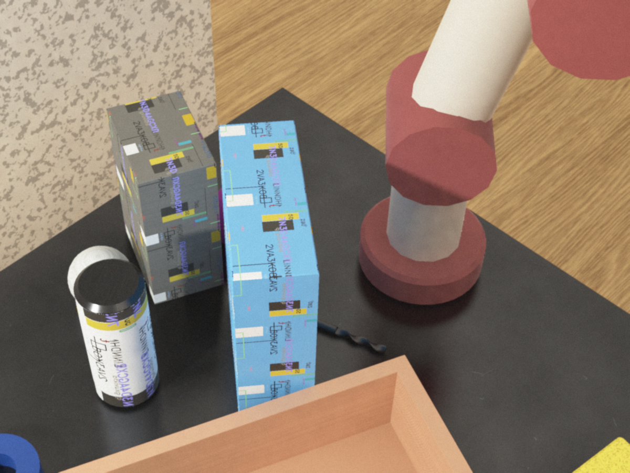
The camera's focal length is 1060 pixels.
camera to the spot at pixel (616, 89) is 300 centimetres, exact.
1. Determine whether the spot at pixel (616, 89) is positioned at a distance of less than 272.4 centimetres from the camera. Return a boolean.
False
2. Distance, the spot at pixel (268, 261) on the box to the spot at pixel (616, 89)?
227 centimetres.
